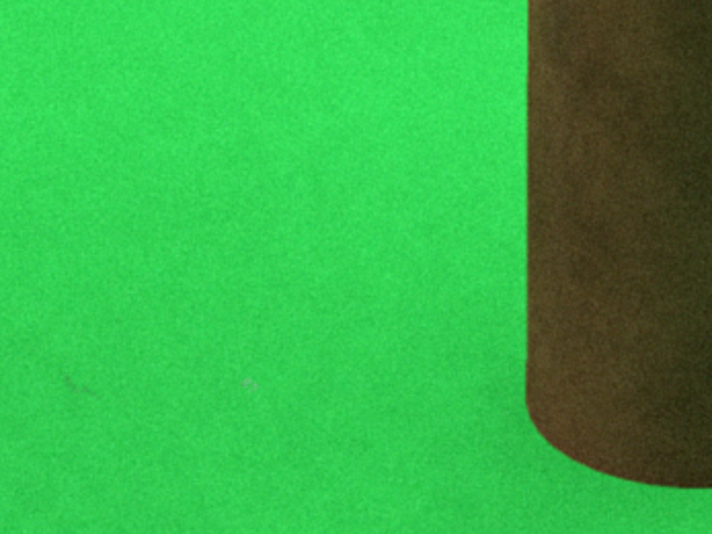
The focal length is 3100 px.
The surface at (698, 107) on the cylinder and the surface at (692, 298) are 0.7 in apart.
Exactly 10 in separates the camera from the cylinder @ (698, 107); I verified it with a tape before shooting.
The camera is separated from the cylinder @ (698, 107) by 10 in.
